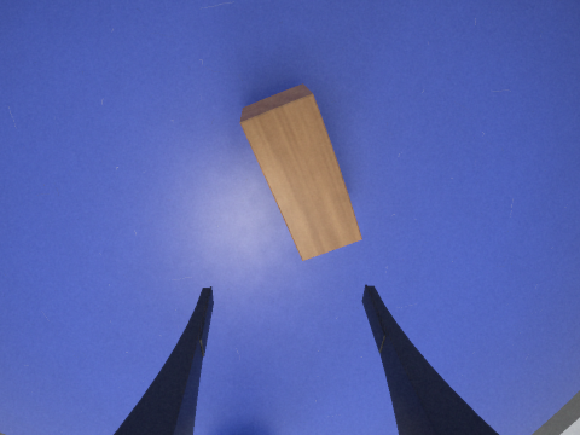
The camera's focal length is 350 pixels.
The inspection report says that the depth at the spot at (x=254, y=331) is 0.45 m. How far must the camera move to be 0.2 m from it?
0.25 m
